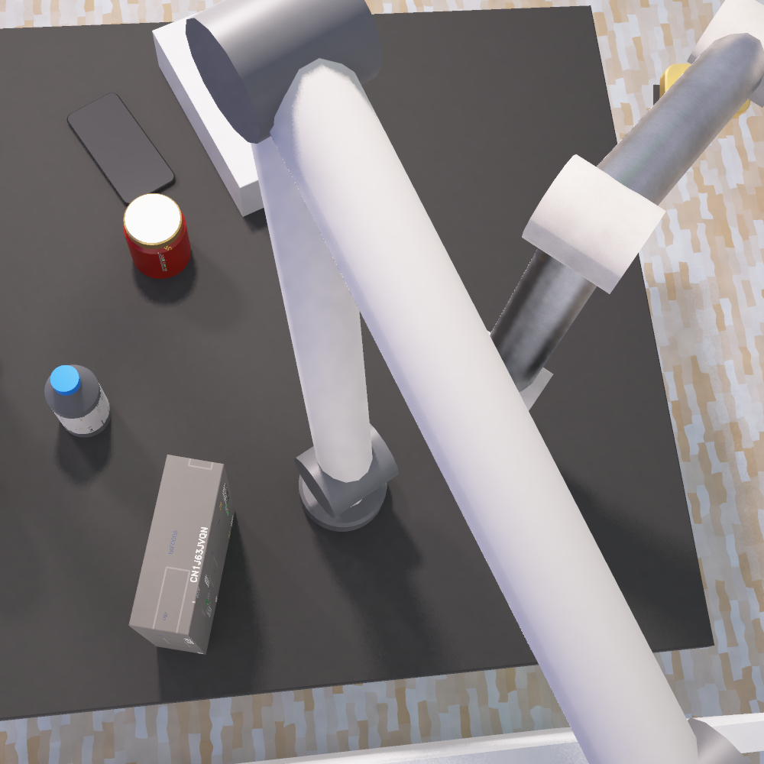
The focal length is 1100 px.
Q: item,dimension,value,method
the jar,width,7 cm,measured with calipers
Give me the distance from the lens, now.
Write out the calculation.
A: Real size = 7.0 cm (as stated)
Opposite edges: (128, 245), (186, 226)
Size in pixels = sqrt((186 - 128)^2 + (245 - 226)^2) = 61 px
Distance from the camera = focal length * real size / size in pixels = 1100 * 7.0 / 61 = 126.2 cm
